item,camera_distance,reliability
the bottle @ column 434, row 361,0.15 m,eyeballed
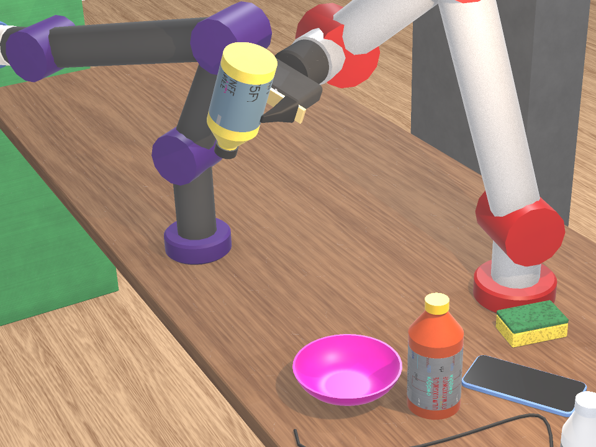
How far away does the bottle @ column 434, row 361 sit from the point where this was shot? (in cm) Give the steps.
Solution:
Actual size ≈ 6.8 cm
Opposite edges: (408, 355), (462, 356)
Size in pixels = sqrt((462 - 408)^2 + (356 - 355)^2) = 54 px
Focal length ≈ 1100 px
Distance = focal length * actual size / size in pixels = 1100 * 6.8 / 54 = 138.5 cm
